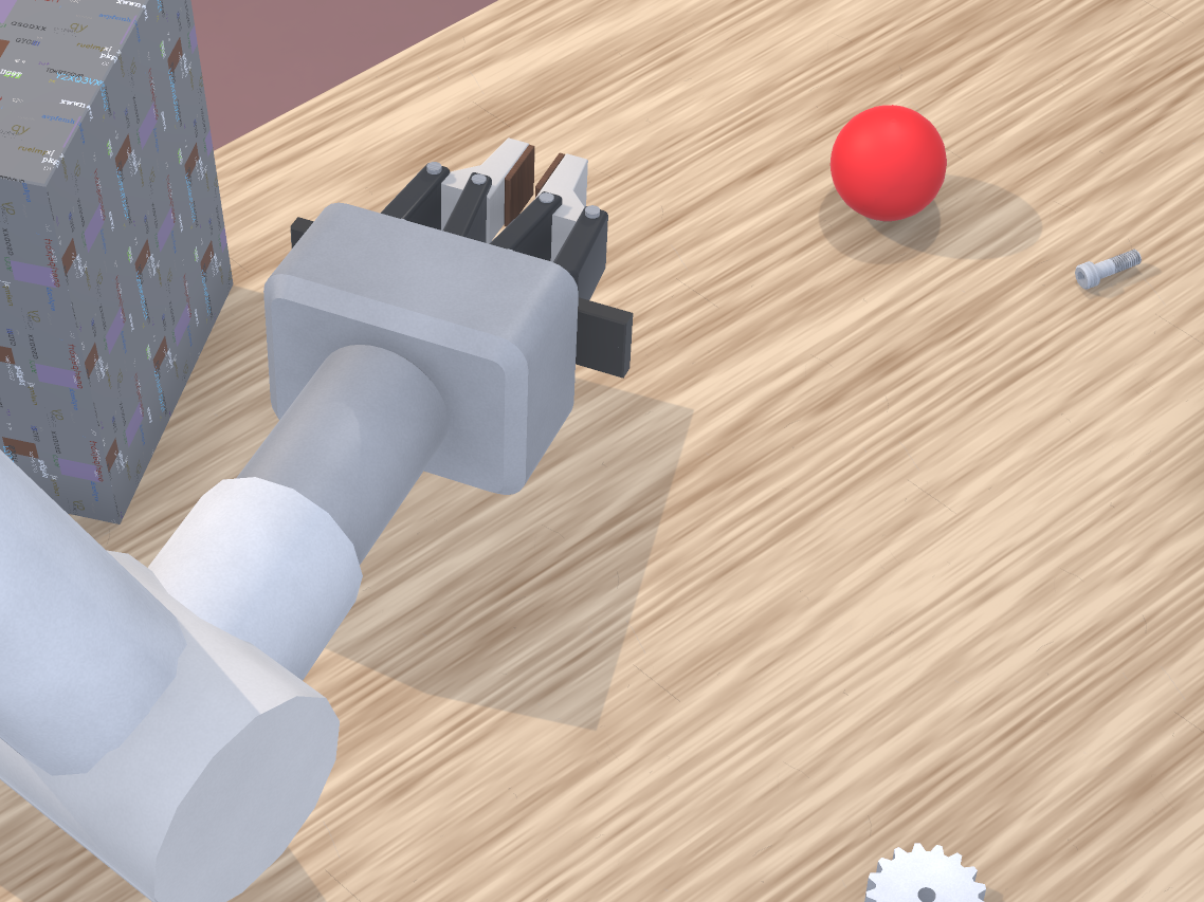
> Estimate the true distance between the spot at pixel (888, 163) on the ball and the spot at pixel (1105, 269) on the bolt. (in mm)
117
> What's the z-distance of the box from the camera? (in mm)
1065
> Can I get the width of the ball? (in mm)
55
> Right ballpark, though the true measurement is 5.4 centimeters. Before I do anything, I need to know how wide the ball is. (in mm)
54
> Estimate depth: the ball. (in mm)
1229
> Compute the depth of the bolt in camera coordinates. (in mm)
1235
